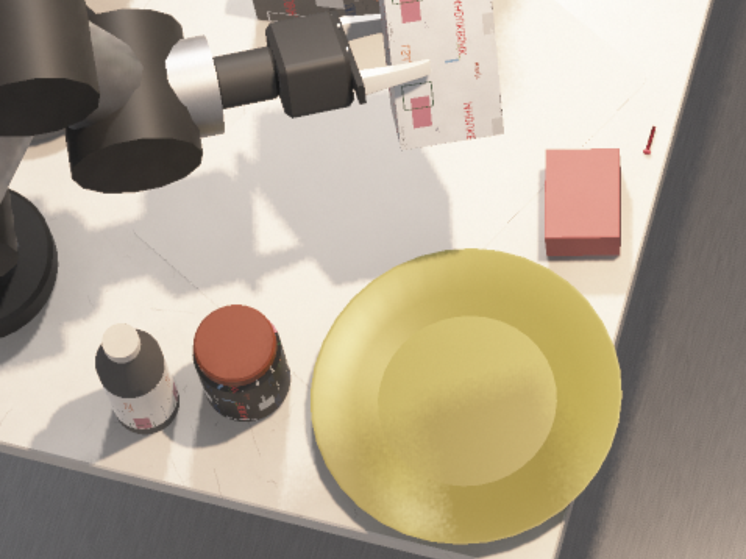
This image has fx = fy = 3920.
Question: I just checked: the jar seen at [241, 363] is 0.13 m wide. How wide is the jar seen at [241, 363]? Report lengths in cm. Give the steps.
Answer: Real size = 13.0 cm (your figure)
Answer: 13.0 cm
